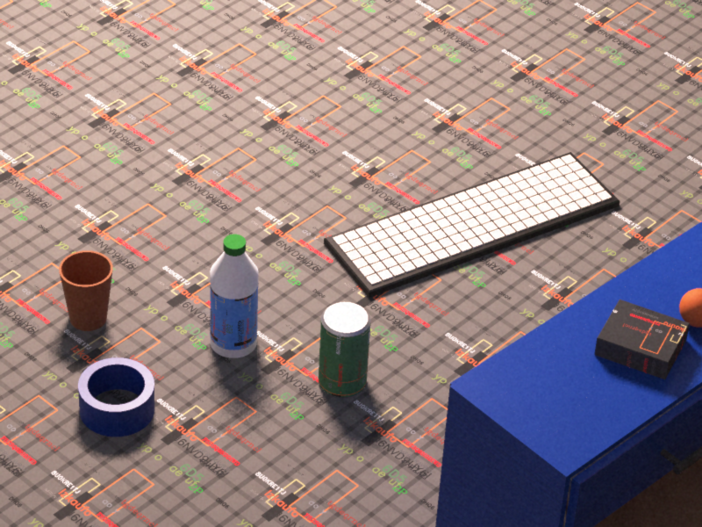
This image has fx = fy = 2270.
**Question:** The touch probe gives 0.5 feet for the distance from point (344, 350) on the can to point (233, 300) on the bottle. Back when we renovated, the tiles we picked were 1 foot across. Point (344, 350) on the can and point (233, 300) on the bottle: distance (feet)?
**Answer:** 0.5 feet

